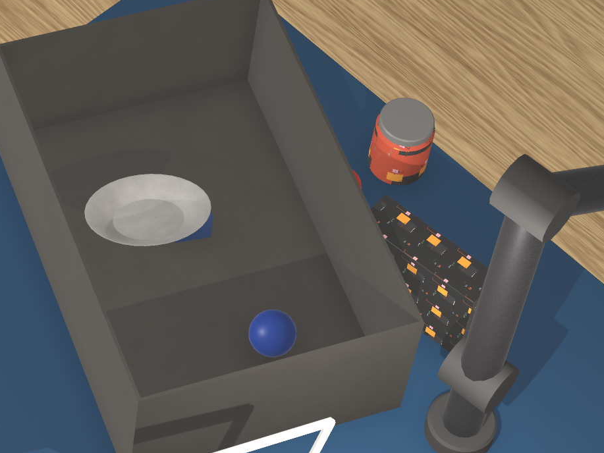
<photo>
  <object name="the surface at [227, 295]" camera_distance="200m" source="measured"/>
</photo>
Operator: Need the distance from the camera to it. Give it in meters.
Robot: About 3.59m, going by the photo. Is 200m a typo?
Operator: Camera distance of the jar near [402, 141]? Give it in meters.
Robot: 3.65m.
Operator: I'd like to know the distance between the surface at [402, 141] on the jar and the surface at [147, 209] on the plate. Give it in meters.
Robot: 0.38m.
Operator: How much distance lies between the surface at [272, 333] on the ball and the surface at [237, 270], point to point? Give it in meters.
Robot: 0.16m.
